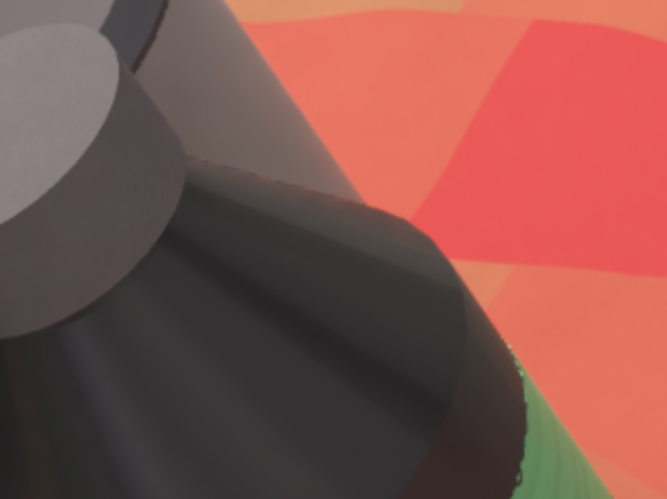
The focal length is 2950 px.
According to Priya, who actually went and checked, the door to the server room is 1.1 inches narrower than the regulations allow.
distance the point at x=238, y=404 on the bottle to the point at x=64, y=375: 0.7 inches
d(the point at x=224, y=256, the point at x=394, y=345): 0.8 inches
